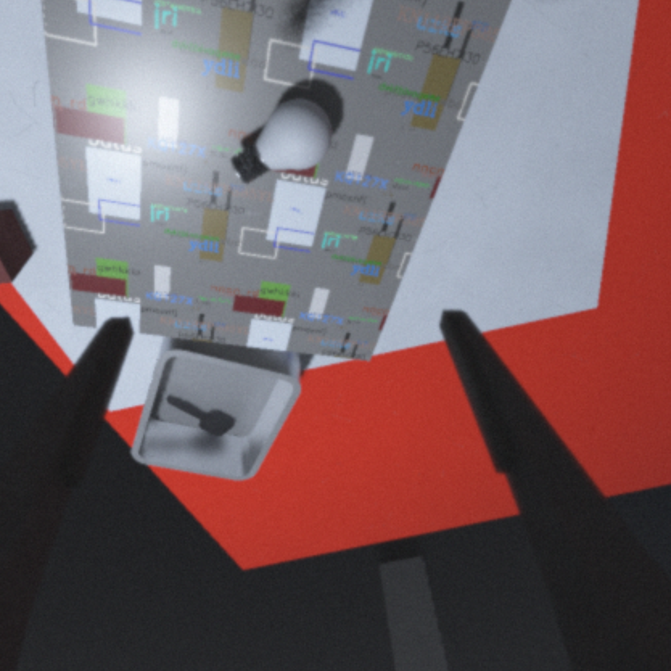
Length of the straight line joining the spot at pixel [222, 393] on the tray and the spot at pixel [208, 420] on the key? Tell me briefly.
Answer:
Straight line: 2.6 cm.
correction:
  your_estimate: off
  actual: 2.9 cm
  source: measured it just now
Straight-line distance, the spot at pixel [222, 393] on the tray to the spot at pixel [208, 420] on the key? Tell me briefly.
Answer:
It comes to 2.9 cm.
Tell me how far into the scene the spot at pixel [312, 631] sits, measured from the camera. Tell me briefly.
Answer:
291.6 cm.
